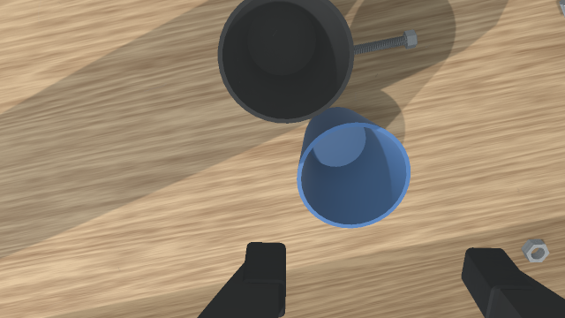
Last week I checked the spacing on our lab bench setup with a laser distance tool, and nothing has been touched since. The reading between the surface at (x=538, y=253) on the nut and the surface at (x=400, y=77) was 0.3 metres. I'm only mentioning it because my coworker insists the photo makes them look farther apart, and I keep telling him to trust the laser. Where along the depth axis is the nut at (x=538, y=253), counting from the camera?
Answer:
0.62 metres.
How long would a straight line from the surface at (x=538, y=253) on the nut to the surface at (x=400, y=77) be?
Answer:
0.3 metres.
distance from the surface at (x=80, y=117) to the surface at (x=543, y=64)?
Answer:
0.519 metres.
